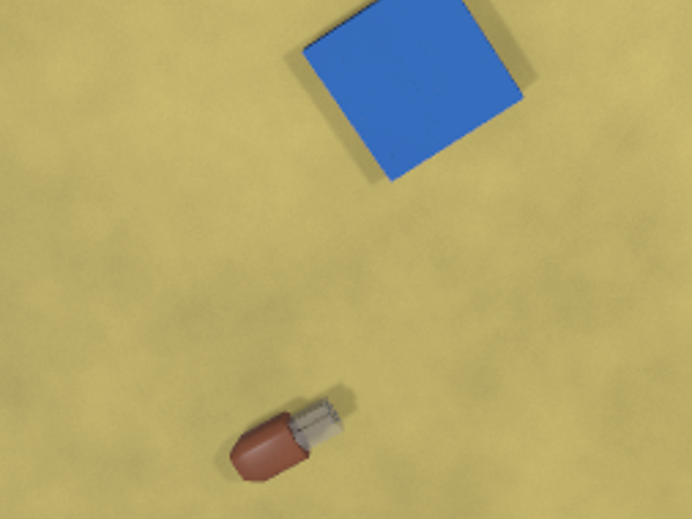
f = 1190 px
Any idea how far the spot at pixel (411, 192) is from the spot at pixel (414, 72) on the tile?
43 mm

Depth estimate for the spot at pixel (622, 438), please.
418 mm

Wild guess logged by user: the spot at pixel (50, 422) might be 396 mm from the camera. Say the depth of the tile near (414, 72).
370 mm

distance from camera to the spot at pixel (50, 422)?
428 mm

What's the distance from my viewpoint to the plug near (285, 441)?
412 mm

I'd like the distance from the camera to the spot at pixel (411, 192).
393 mm

